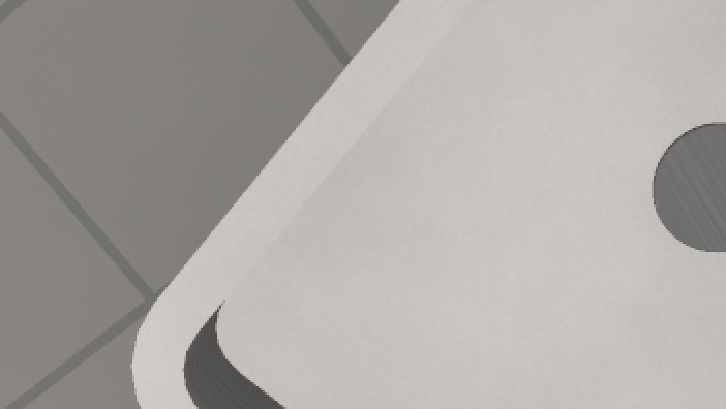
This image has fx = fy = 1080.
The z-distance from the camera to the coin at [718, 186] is 6.7 in.
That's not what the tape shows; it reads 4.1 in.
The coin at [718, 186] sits 4.1 in from the camera.
